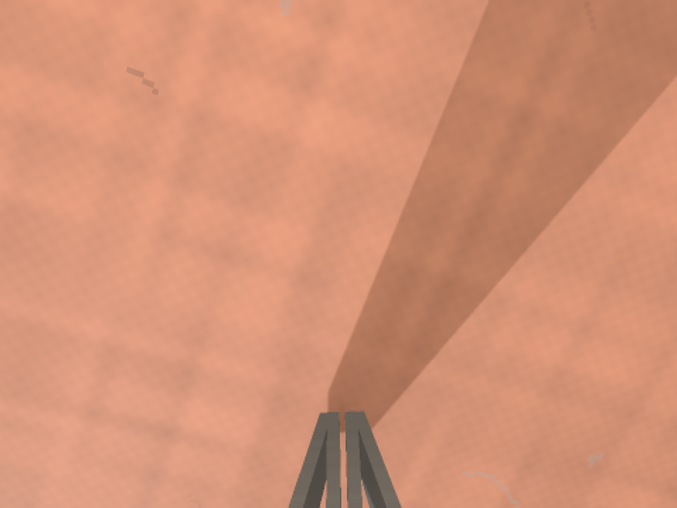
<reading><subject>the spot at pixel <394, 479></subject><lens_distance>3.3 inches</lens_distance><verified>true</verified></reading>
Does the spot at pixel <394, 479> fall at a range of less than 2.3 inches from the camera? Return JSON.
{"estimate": false}
